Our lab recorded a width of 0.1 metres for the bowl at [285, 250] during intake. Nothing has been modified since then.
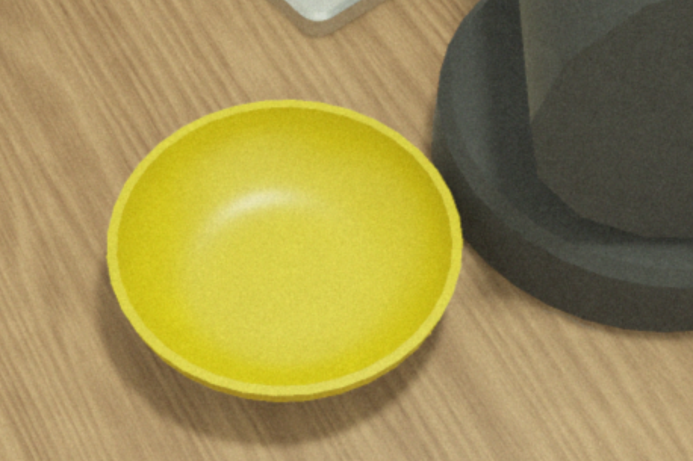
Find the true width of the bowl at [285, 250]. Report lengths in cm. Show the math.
Actual span = 10.0 cm (as stated)
So the width is 10.0 cm.
